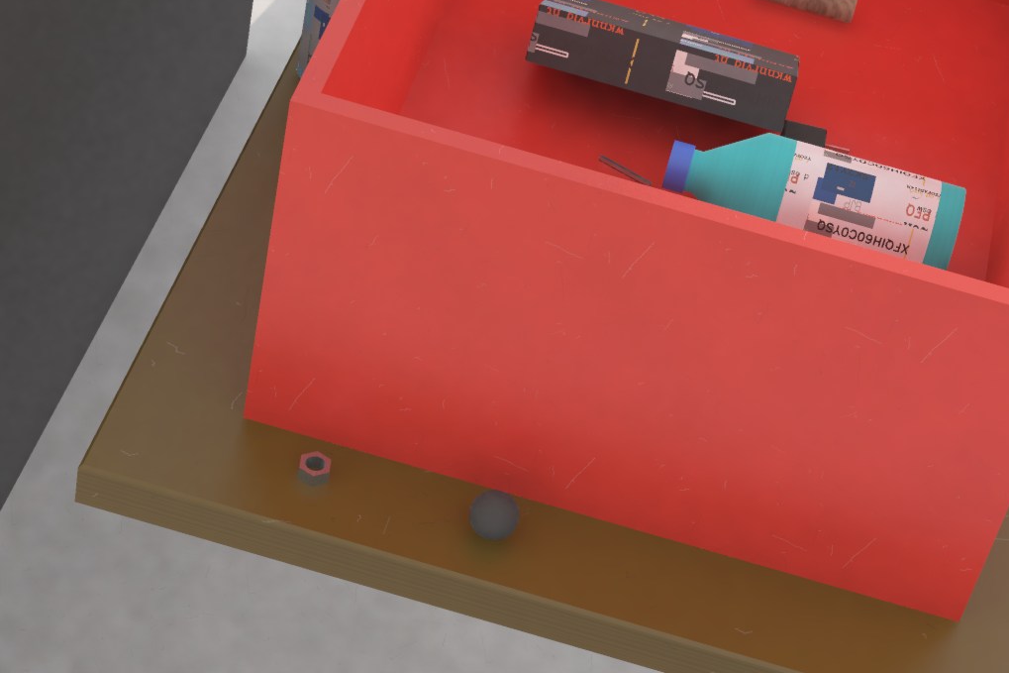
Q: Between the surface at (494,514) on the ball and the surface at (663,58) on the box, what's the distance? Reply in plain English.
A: It comes to 0.4 meters.
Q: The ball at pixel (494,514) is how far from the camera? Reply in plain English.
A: Depth: 1.4 meters.
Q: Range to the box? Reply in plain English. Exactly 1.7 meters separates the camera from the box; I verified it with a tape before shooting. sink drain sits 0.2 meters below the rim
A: Using the given value, 1.7 meters.
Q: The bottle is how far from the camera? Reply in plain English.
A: Depth: 1.6 meters.
